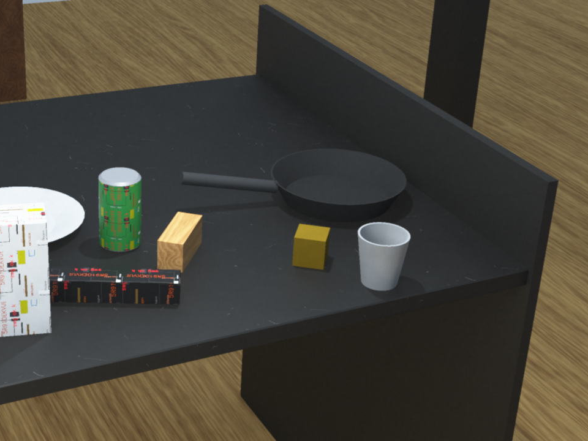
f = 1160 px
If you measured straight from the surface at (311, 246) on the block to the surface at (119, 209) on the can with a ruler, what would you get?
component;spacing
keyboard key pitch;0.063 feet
1 foot.
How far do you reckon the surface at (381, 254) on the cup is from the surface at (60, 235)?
1.7 feet.
